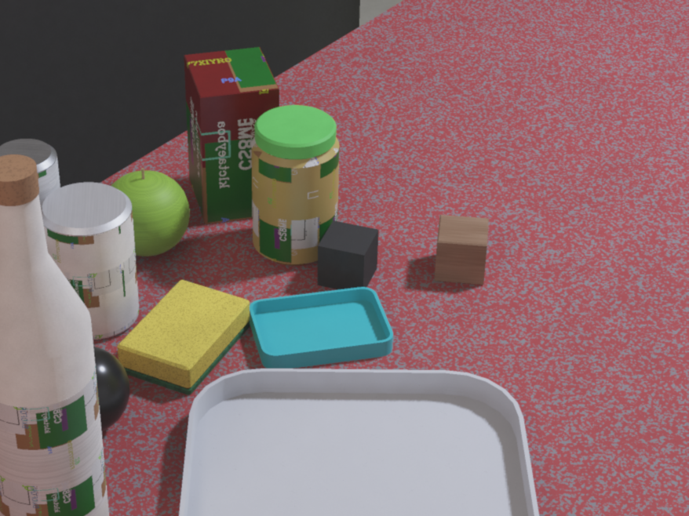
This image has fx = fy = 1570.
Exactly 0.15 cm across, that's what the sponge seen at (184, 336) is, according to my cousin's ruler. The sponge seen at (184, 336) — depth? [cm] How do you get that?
0.15 cm can't be right, so I'll go by the picture.
Actual size: about 7.1 cm
Edge pixels: (153, 308), (217, 363)
Size in pixels = sqrt((217 - 153)^2 + (363 - 308)^2) = 84 px
Distance = focal length * actual size / size in pixels = 1570 * 7.1 / 84 = 132.7 cm
